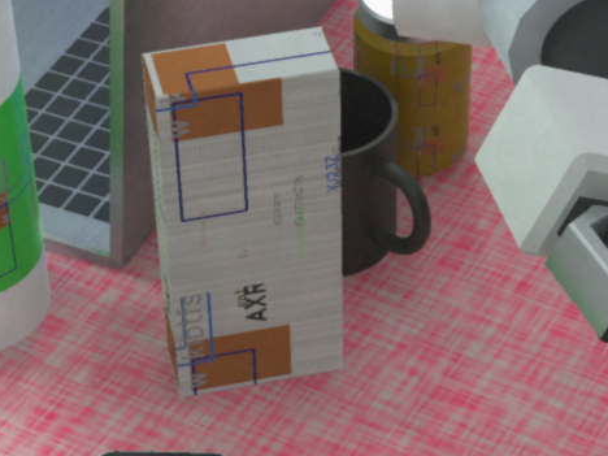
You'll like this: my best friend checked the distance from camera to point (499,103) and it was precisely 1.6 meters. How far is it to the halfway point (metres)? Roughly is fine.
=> 0.8
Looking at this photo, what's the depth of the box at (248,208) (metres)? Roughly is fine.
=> 1.28
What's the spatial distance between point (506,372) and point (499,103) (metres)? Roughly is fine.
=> 0.29
